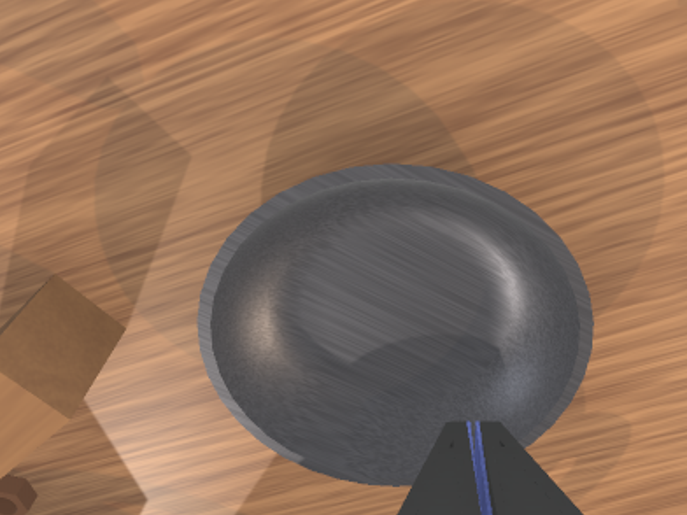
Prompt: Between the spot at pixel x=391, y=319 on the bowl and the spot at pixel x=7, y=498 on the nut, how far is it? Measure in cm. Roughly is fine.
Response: approximately 13 cm

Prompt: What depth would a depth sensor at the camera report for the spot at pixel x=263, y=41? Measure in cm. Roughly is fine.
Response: approximately 14 cm

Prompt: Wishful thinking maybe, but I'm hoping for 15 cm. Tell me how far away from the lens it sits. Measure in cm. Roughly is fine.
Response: approximately 14 cm

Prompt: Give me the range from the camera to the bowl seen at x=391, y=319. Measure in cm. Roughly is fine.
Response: approximately 17 cm

